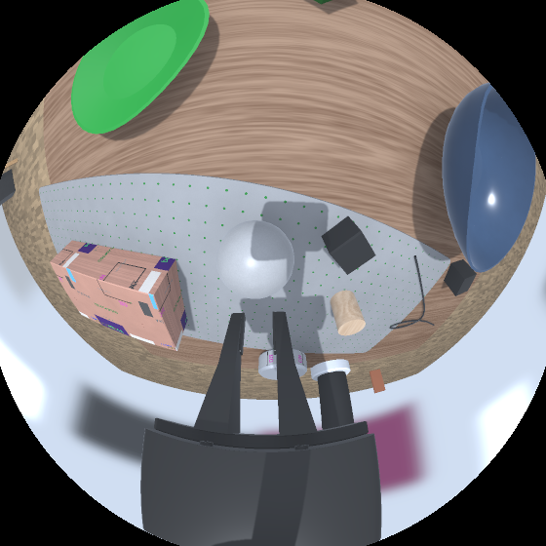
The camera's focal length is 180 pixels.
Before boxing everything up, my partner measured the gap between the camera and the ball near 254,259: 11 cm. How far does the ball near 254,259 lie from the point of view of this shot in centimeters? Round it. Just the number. 11
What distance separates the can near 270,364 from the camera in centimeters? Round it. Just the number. 28
